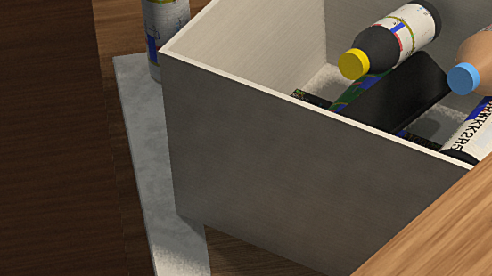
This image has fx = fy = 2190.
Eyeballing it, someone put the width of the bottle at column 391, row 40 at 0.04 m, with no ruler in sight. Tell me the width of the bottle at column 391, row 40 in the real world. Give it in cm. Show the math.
Depth ~ 227.0 cm
Opposite edges: (377, 22), (401, 61)
Span in pixels = sqrt((401 - 377)**2 + (61 - 22)**2) = 46 px
Actual span = depth * span in pixels / focal length = 227.0 * 46 / 2190 = 4.8 cm
